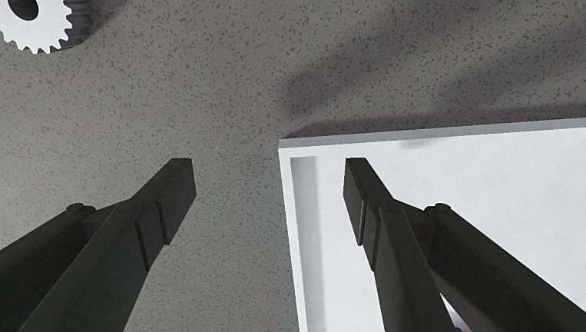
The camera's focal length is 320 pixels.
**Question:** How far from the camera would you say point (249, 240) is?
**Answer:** ~19.8 cm

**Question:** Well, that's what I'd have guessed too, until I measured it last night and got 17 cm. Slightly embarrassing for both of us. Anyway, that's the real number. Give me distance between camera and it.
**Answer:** 17 cm

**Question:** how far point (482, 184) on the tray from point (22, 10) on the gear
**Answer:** ~19.8 cm

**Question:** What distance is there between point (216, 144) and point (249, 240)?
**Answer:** ~5.8 cm

